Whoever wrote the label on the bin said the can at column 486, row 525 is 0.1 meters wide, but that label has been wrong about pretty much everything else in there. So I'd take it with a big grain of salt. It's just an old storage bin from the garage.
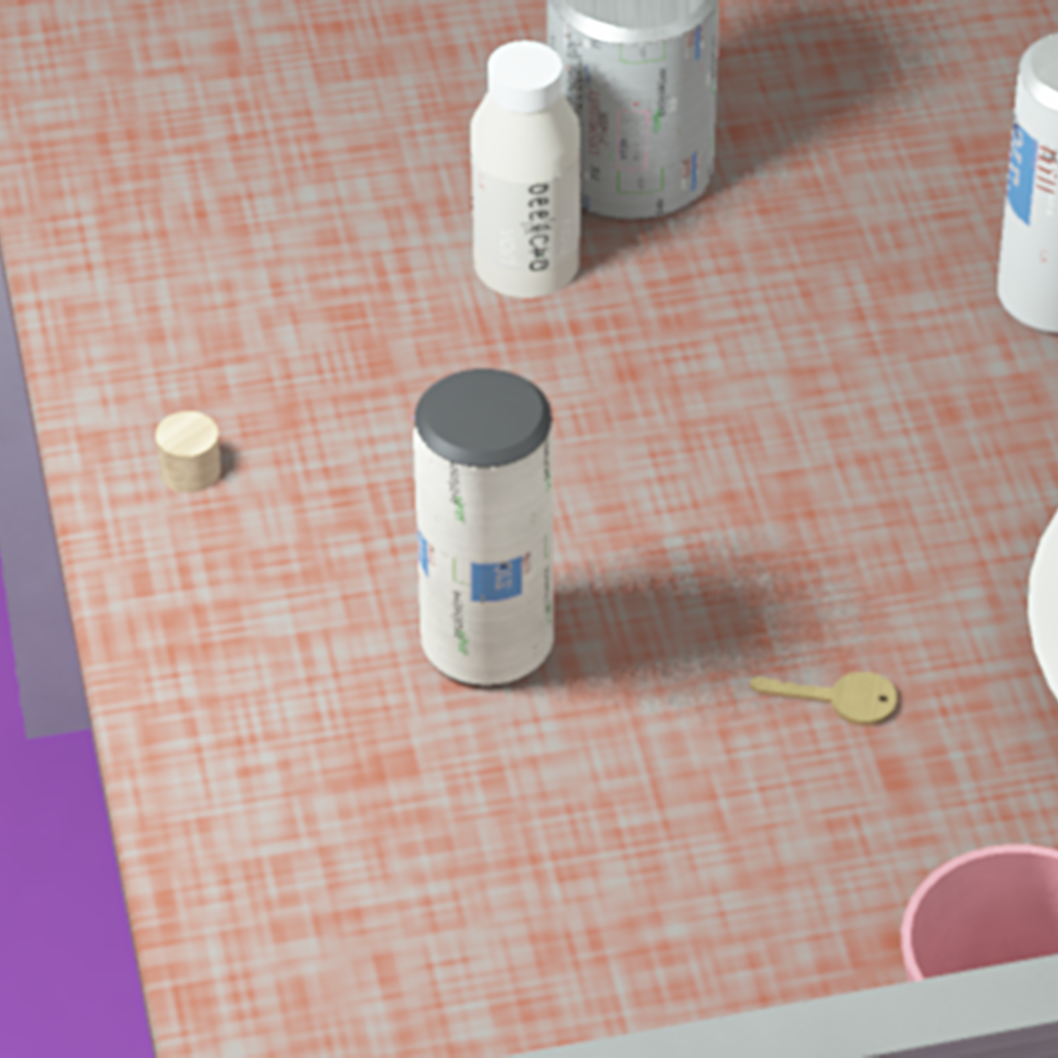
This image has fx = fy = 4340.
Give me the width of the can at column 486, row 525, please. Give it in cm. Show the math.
Distance ≈ 168.2 cm
Endpoints: (417, 526), (552, 526)
Span in pixels = 552 − 417 = 135 px
True span = distance × span in pixels / focal length = 168.2 × 135 / 4340 = 5.2 cm
